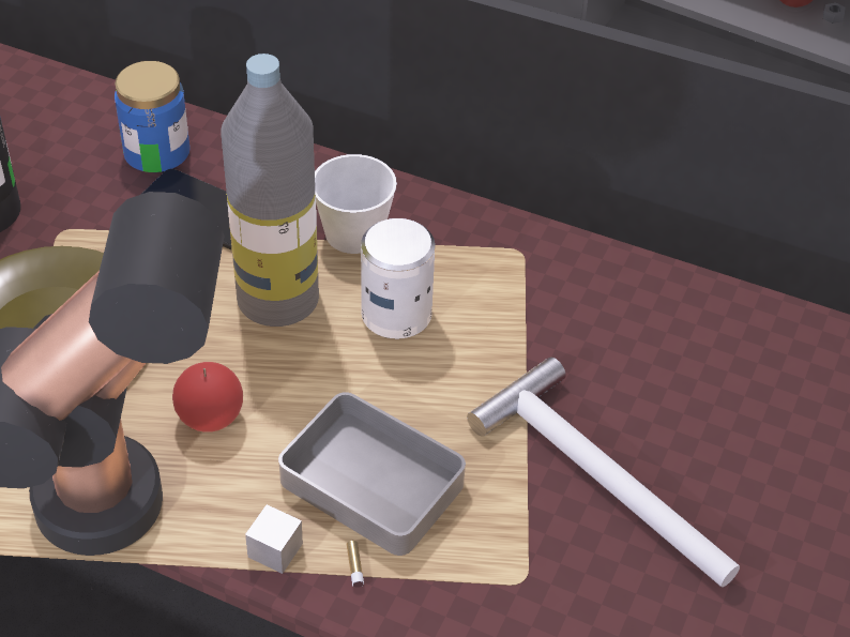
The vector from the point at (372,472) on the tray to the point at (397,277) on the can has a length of 19 cm.
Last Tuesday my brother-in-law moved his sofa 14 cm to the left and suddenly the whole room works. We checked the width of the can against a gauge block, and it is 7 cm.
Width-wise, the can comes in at 7 cm.
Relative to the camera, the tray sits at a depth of 138 cm.
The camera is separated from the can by 142 cm.
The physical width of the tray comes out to 15 cm.
